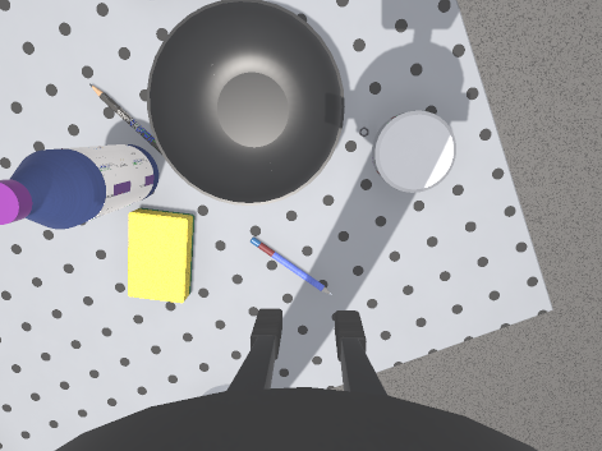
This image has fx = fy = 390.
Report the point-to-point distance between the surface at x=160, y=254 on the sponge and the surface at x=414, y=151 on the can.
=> 305 millimetres
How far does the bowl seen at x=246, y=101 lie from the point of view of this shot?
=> 435 millimetres
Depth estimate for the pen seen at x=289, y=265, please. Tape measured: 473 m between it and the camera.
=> 473 m can't be right. It looks like about 473 millimetres.
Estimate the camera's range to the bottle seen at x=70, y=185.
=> 313 millimetres
